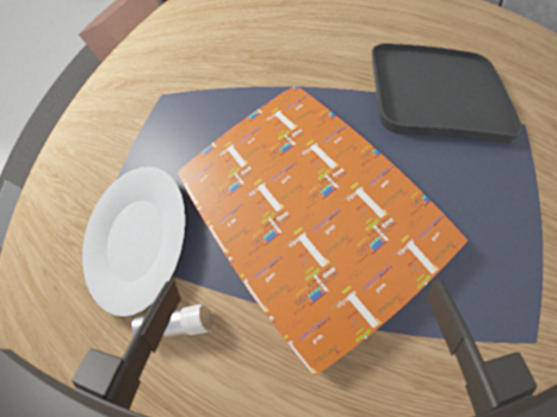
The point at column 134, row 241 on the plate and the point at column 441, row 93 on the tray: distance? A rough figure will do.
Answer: The distance is about 0.33 m.
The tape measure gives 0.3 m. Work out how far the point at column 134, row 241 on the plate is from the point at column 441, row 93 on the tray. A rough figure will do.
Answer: No need to estimate: it's 0.3 m.
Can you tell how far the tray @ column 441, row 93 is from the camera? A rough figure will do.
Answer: Depth: 0.19 m.
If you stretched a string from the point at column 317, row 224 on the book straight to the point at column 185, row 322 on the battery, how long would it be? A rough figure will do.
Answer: It comes to 0.11 m.
